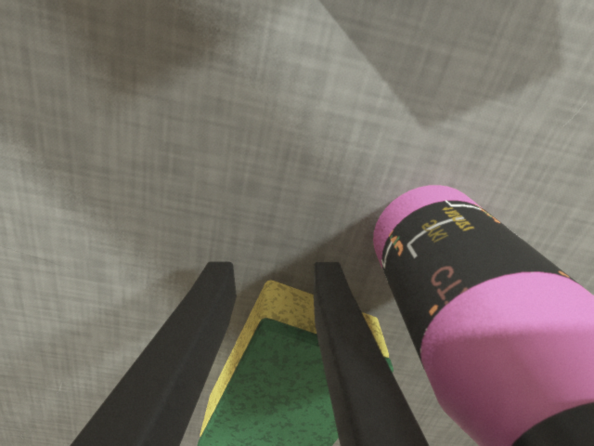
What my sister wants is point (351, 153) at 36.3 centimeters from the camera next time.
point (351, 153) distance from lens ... 11.8 centimeters.
